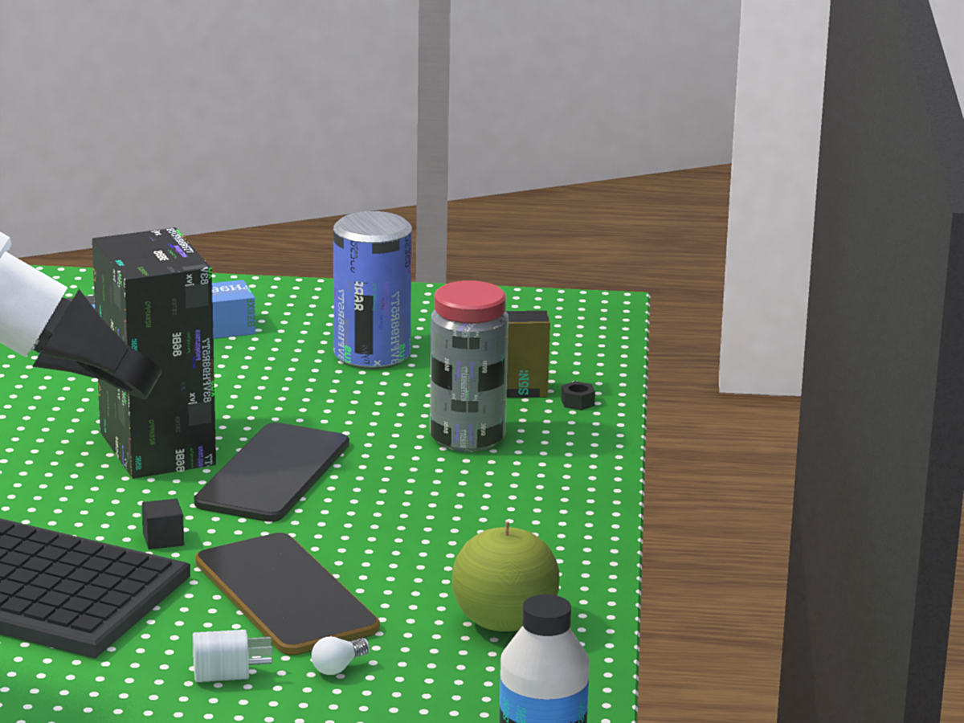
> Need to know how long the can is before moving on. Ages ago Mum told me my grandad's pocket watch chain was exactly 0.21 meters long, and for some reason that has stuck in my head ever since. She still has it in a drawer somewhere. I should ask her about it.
roughly 0.13 meters
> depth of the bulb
roughly 1.82 meters
